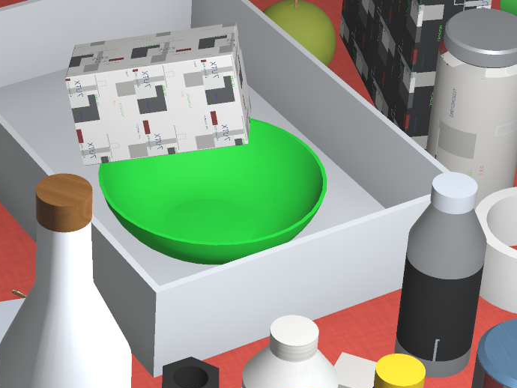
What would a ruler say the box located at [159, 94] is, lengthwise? I'd put the box located at [159, 94] at 0.131 m.
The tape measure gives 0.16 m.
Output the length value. 0.16 m end to end.
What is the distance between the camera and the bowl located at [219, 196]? The camera is 1.966 m from the bowl located at [219, 196].
